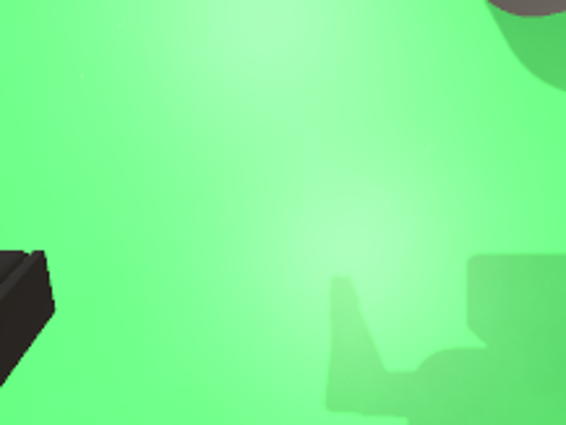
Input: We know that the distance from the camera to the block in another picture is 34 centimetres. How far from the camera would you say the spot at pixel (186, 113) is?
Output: 28.7 centimetres
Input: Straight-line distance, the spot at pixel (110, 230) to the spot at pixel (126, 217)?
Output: 1 centimetre
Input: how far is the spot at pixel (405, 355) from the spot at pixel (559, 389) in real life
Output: 6.9 centimetres
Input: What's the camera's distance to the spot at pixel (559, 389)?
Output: 27.8 centimetres
